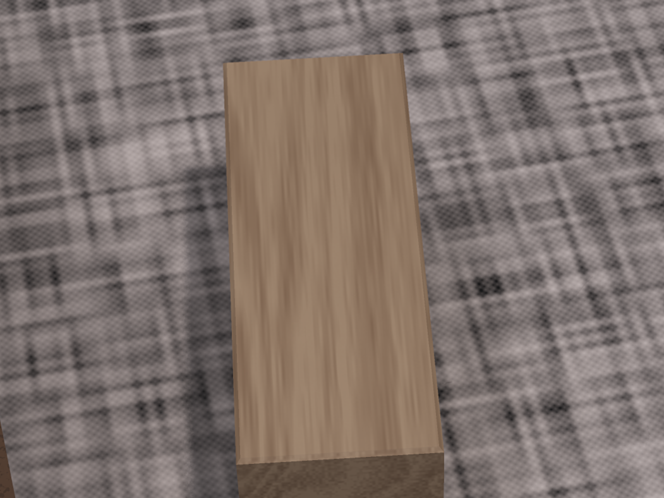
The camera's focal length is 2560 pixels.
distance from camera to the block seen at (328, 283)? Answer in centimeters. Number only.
74.2
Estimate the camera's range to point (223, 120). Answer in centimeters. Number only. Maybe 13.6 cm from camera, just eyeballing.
90.2
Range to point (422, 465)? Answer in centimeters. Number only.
70.4
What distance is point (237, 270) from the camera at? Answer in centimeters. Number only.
74.6
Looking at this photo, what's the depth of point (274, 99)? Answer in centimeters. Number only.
79.4
